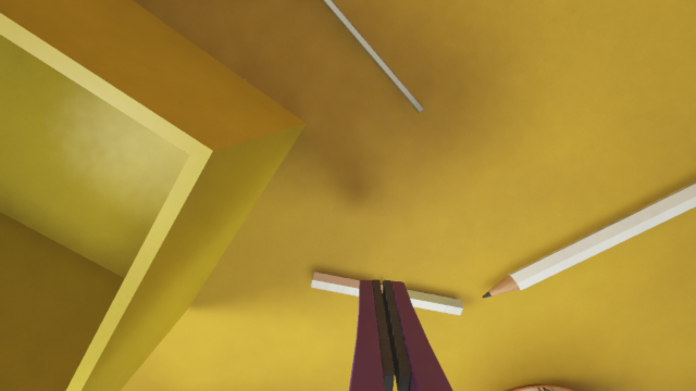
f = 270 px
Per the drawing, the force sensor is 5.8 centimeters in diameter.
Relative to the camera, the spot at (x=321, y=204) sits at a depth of 12 centimeters.
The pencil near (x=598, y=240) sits 11 centimeters from the camera.
